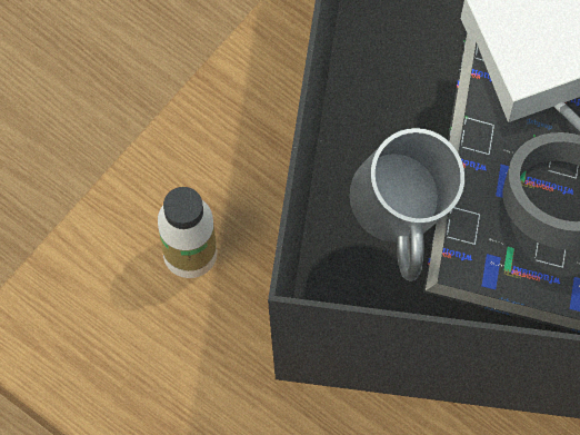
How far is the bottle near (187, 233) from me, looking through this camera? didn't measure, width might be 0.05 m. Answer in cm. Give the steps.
Physical span ~ 4.1 cm
Opposite edges: (160, 236), (213, 228)
Span in the image = sqrt((213 - 160)**2 + (236 - 228)**2) = 54 px
Focal length ~ 3300 px
Depth = focal length * physical span / span in the image = 3300 * 4.1 / 54 = 250.6 cm
